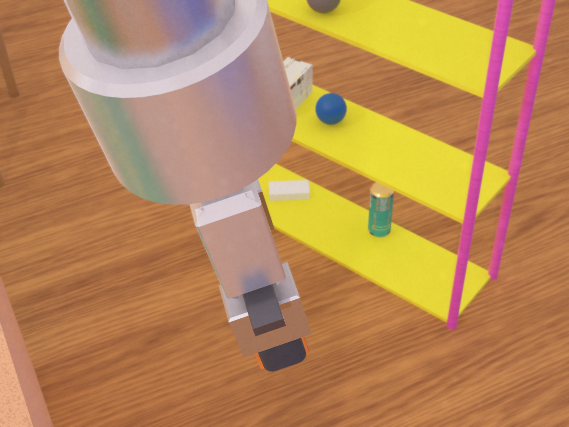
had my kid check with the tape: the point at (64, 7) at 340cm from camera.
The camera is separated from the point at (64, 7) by 340cm.
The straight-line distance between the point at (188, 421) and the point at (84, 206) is 81.4cm.
